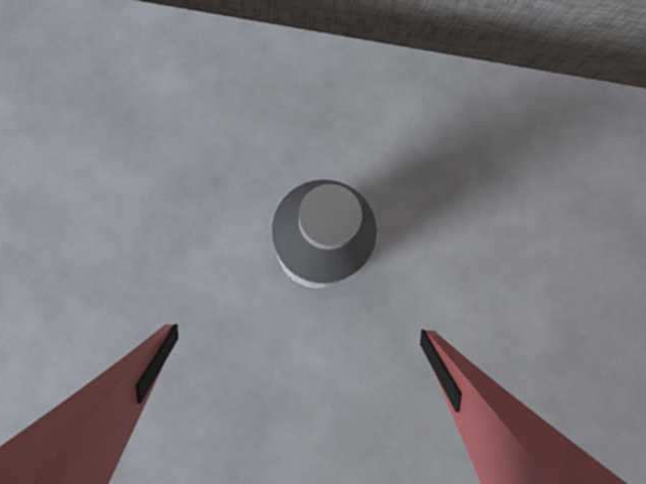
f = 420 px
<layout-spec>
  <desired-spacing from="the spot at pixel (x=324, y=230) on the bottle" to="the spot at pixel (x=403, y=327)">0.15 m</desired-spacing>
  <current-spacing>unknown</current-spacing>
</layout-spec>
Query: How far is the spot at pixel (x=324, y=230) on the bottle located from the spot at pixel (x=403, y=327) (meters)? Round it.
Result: approx 0.16 m
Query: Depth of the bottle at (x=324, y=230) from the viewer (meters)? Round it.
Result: It's about 0.2 m away.
